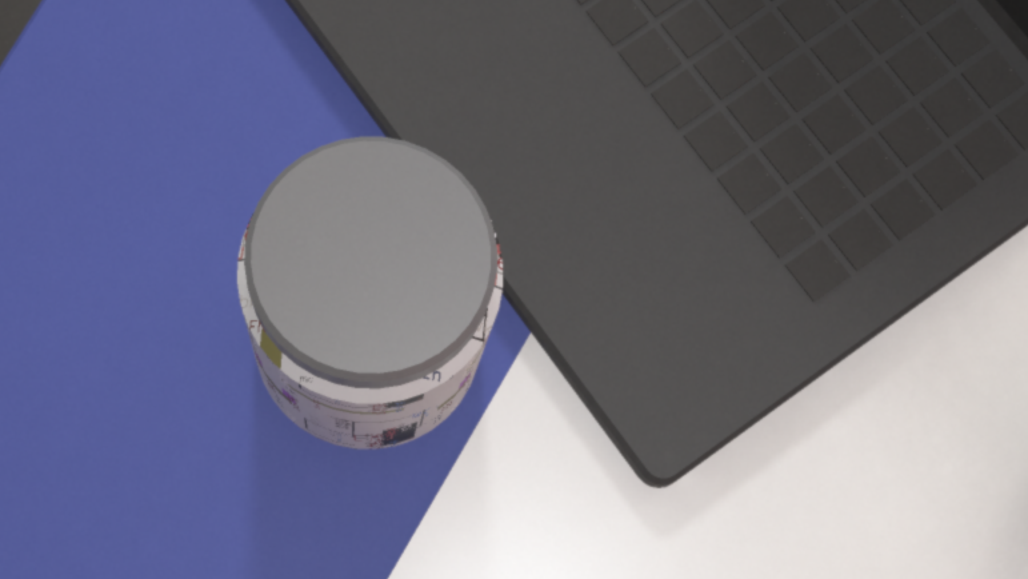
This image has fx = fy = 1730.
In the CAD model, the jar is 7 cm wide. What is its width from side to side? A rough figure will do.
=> 7 cm
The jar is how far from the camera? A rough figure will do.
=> 45 cm
